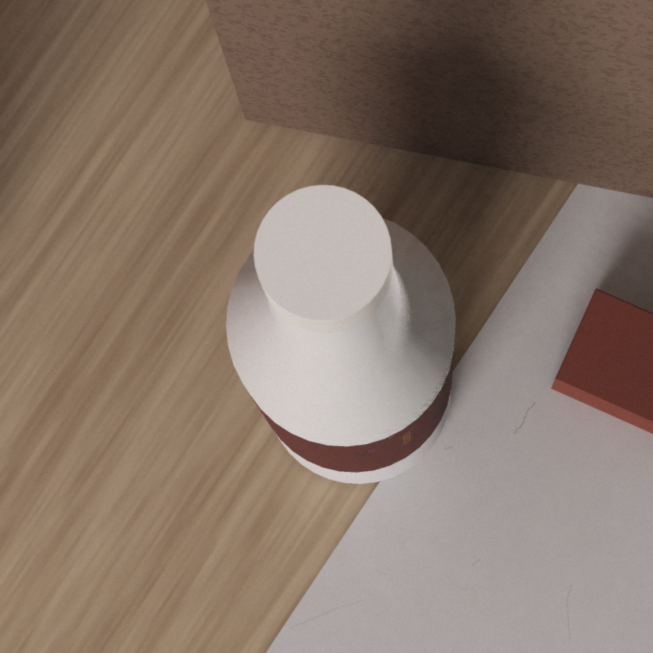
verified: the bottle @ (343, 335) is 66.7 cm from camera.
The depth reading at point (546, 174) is 95.8 cm.
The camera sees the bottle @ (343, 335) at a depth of 66.7 cm.
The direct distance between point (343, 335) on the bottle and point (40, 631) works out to 33.5 cm.
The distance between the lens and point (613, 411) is 93.1 cm.
